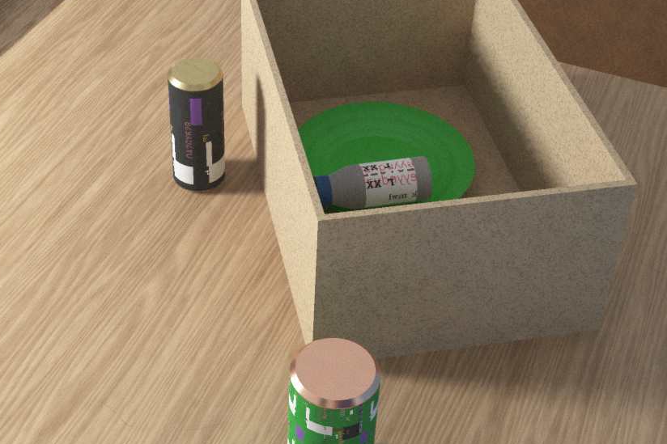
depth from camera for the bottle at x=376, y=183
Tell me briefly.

Close to 110.3 centimetres.

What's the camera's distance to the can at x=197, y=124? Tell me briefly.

Around 111.4 centimetres.

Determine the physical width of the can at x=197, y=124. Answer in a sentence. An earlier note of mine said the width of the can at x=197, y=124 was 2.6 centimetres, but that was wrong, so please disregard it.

It's about 5.2 centimetres across.

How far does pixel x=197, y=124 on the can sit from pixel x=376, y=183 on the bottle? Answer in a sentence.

I'd say 18.1 centimetres.

